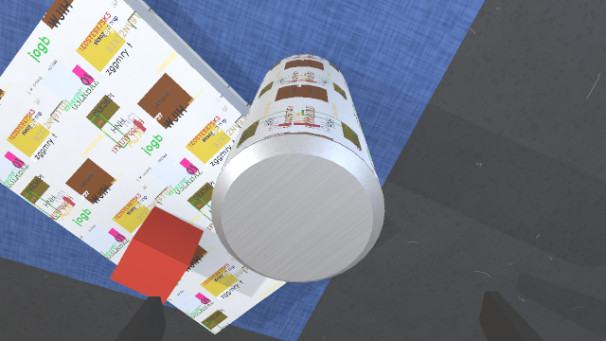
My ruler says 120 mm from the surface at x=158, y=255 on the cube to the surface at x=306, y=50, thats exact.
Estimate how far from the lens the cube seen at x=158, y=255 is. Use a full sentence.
Seen from the camera, the cube seen at x=158, y=255 lies at a depth of 186 mm.
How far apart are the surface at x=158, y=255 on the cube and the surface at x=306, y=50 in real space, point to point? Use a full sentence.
Between the surface at x=158, y=255 on the cube and the surface at x=306, y=50, the distance is 120 mm.
